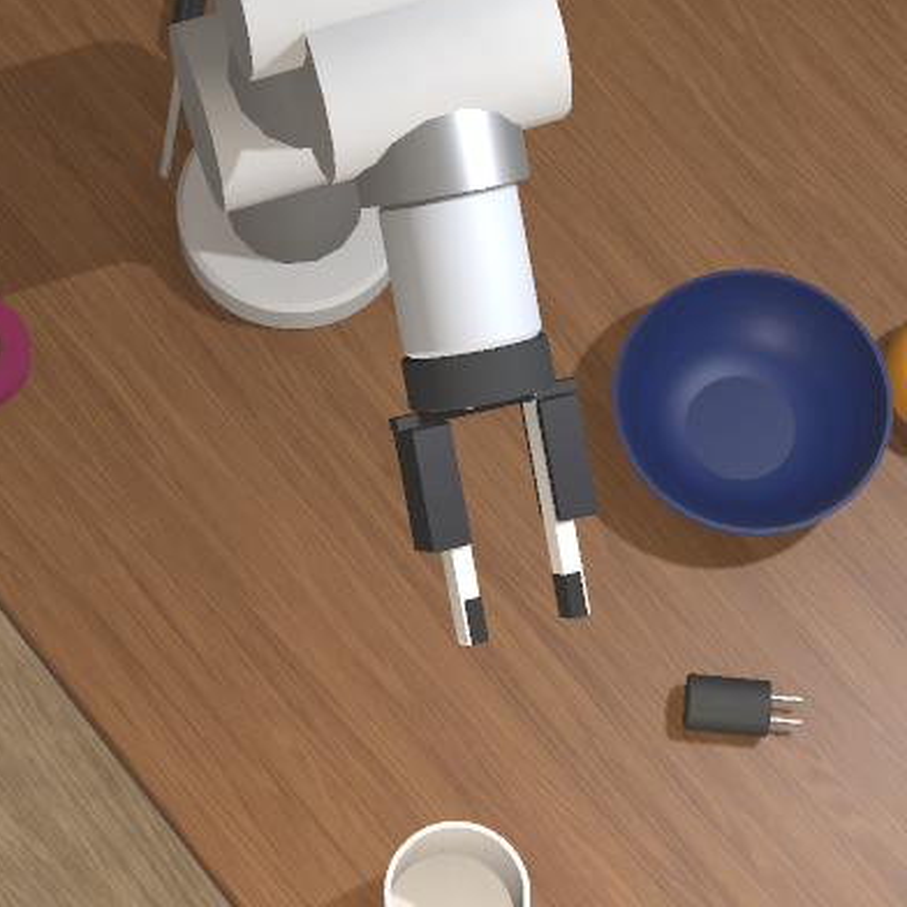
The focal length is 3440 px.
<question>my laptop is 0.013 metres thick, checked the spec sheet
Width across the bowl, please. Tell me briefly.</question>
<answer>I'd say 0.15 metres.</answer>
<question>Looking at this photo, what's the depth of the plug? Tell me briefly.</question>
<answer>It's roughly 1.88 metres from the lens.</answer>
